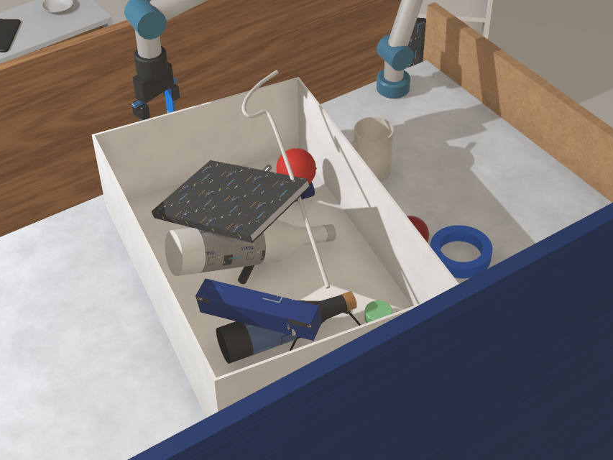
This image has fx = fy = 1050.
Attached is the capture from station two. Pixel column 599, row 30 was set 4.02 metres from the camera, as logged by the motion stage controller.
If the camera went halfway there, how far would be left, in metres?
2.01 metres
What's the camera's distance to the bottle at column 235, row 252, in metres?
1.73 metres
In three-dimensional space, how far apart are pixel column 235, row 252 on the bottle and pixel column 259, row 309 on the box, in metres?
0.14 metres
